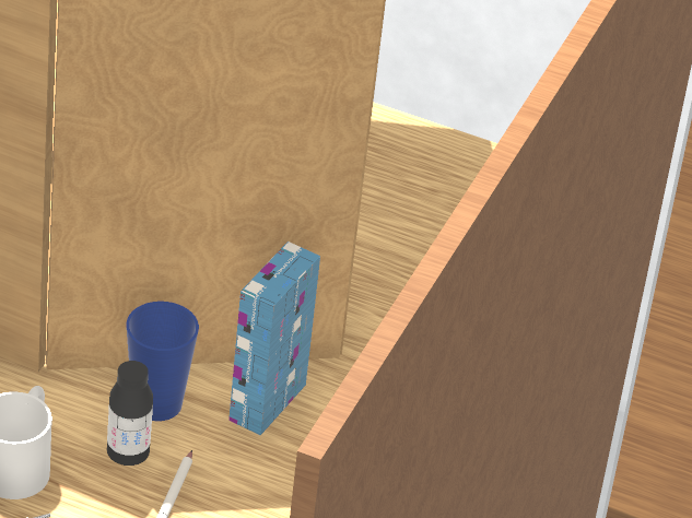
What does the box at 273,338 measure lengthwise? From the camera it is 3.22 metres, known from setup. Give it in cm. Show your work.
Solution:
Depth ≈ 322.0 cm (your figure)
Opposite edges: (262, 432), (283, 245)
Size in the image = √((283 − 262)² + (432 − 245)²) = 188 px
Focal length ≈ 3250 px
Physical size = depth × size in the image ÷ focal length = 322.0 × 188 ÷ 3250 = 18.6 cm
